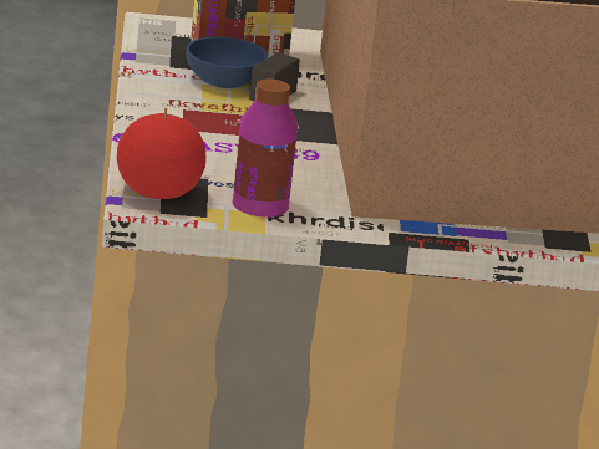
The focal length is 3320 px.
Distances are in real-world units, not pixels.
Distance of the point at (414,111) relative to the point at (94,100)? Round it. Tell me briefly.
257 cm

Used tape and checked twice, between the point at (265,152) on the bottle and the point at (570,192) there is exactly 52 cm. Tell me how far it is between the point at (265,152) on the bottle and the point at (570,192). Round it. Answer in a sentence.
The stated value is 52 cm.

